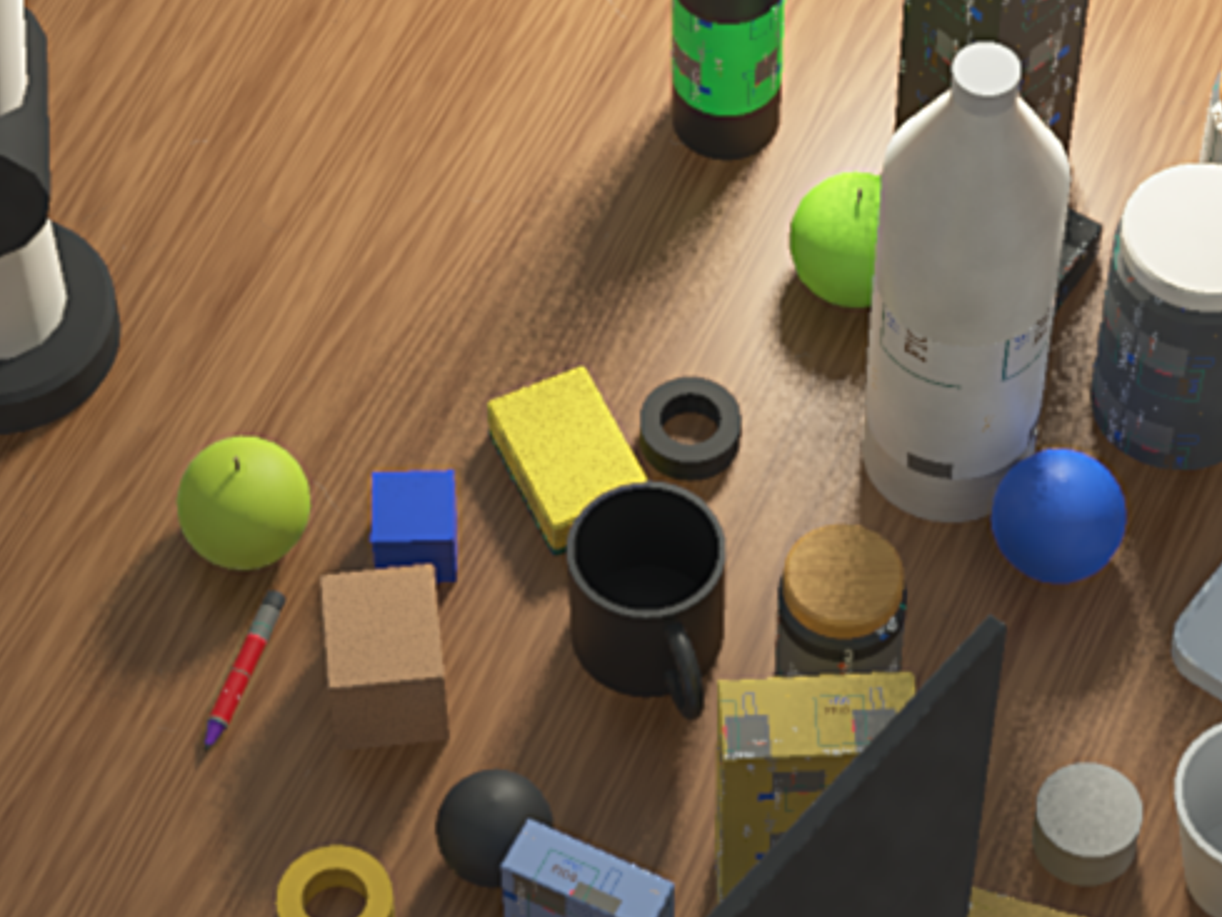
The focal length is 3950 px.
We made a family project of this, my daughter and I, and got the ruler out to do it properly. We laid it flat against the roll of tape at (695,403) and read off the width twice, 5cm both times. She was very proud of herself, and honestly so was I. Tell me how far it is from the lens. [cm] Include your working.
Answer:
True span: about 5.0 cm (given)
Edge pixels: (640, 429), (740, 429)
Span in pixels = 740 - 640 = 100 px
Depth = focal length * true span / span in pixels = 3950 * 5.0 / 100 = 197.5 cm
